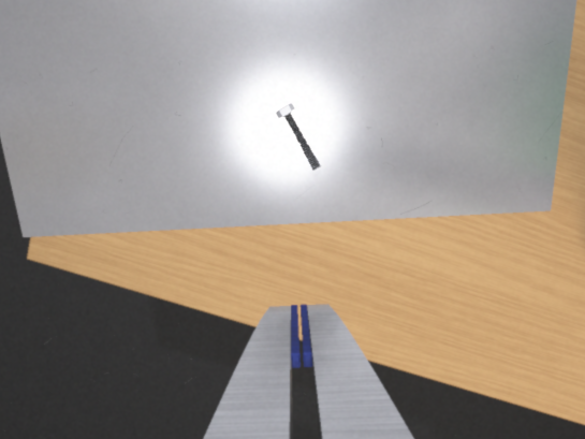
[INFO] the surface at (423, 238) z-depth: 32.5cm
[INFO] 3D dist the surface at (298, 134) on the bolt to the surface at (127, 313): 87.6cm
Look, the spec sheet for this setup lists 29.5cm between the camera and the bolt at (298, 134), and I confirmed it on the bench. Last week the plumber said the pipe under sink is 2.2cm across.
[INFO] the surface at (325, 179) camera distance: 31.2cm
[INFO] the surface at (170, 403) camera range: 106.1cm
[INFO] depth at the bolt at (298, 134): 29.5cm
